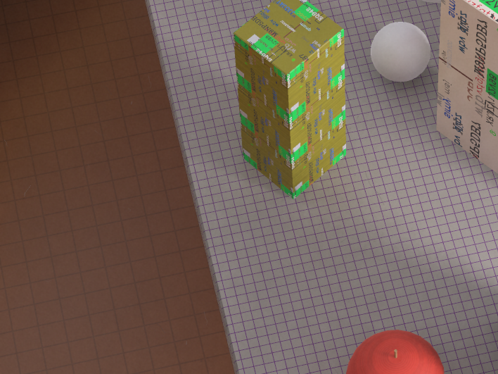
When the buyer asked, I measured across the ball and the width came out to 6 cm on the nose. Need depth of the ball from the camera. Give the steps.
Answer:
Real size ≈ 6.0 cm (as stated)
Edges: (371, 51), (430, 51)
Size in the image = 430 - 371 = 59 px
Focal length ≈ 2320 px
Depth = focal length · real size / size in the image = 2320 · 6.0 / 59 = 235.9 cm
